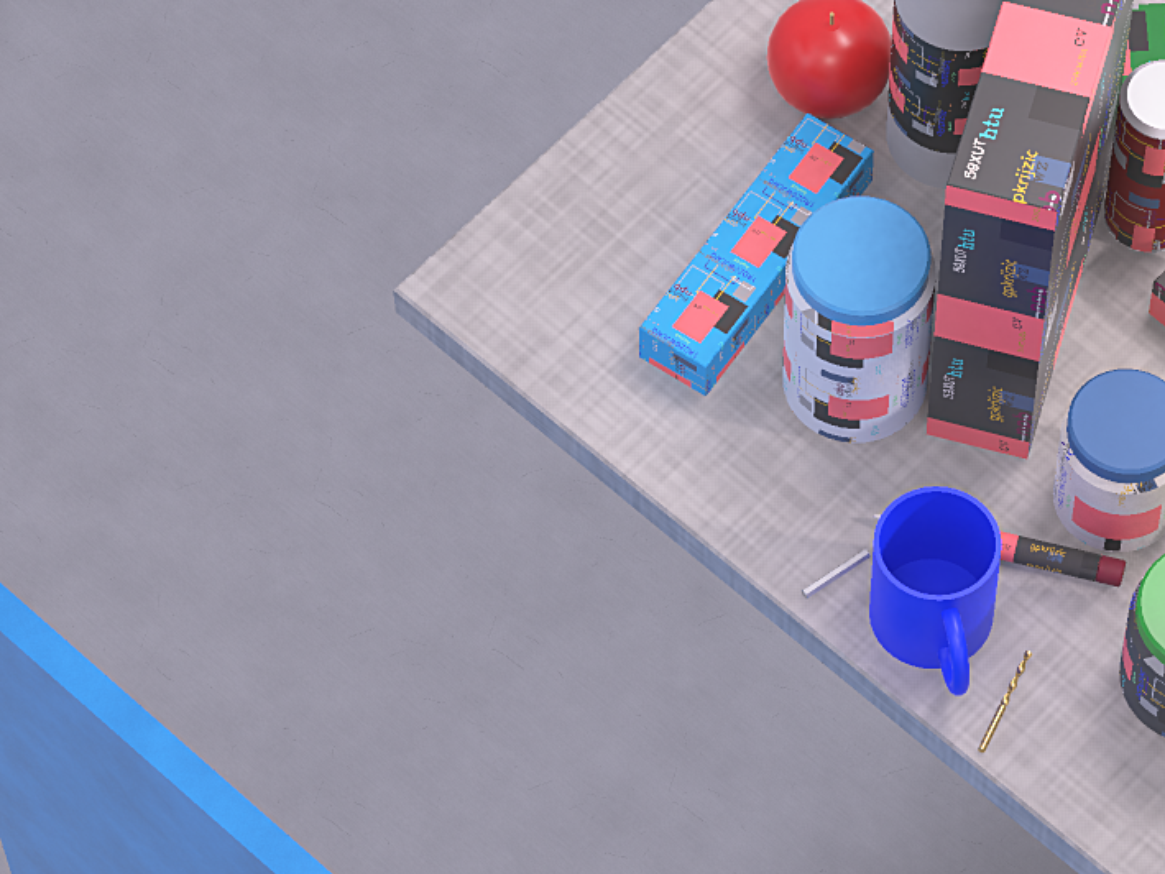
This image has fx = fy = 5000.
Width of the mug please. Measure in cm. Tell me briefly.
That'd be about 7 centimetres.
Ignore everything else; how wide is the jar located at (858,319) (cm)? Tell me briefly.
Something like 8 centimetres.
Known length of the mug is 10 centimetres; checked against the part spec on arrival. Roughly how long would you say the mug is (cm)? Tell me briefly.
10 centimetres end to end.
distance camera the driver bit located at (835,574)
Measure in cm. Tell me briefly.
That's 267 centimetres.
